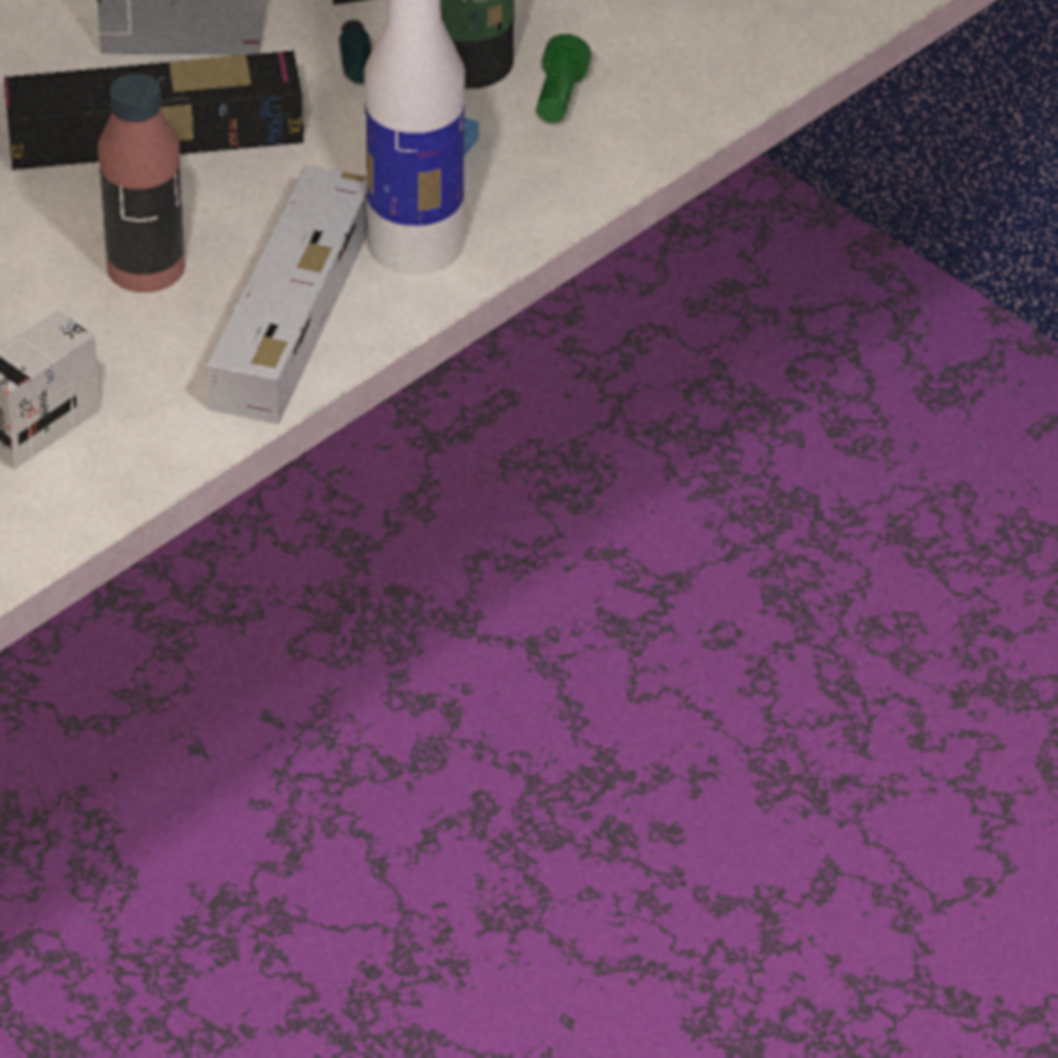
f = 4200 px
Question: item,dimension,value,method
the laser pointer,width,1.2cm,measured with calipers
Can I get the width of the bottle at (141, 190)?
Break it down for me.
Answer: Distance from the camera ≈ 254.2 cm
Opposite edges: (102, 185), (181, 180)
Size in pixels = sqrt((181 - 102)^2 + (185 - 180)^2) = 79 px
True size = distance from the camera * size in pixels / focal length = 254.2 * 79 / 4200 = 4.8 cm
